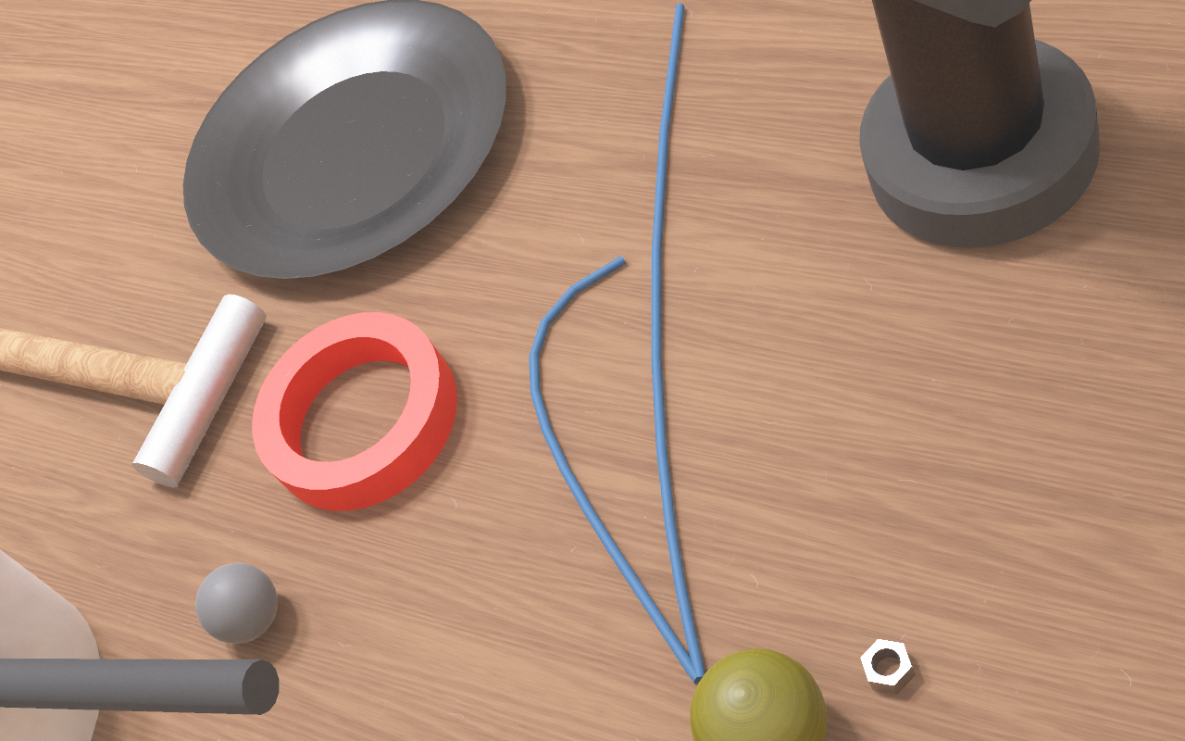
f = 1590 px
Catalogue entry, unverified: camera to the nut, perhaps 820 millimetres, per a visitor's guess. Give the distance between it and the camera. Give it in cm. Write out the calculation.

True size ≈ 1.9 cm
Edge pixels: (866, 674), (909, 658)
Size in pixels = √((909 - 866)² + (674 - 658)²) = 46 px
Depth = focal length × true size / size in pixels = 1590 × 1.9 / 46 = 65.7 cm
